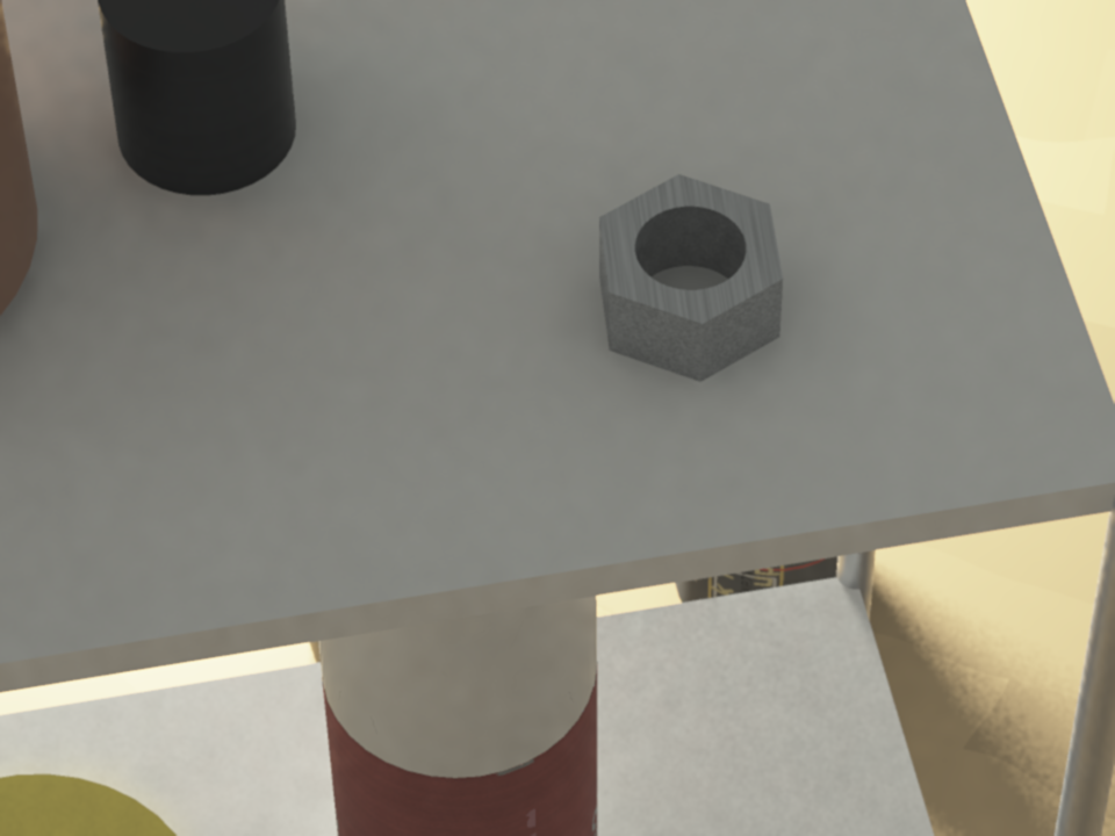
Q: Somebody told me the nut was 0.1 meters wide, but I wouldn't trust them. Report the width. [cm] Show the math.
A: Distance from the camera ≈ 70.5 cm
Edges: (599, 278), (782, 278)
Apparent size = 782 - 599 = 183 px
Focal length ≈ 3830 px
Physical size = distance from the camera * apparent size / focal length = 70.5 * 183 / 3830 = 3.4 cm
